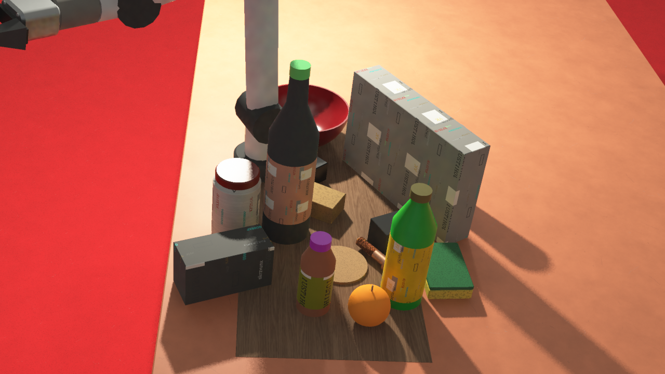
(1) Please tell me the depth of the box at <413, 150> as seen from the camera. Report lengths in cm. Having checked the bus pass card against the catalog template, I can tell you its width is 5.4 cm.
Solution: 146 cm
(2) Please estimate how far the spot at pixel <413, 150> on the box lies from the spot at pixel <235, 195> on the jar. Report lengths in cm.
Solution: 30 cm
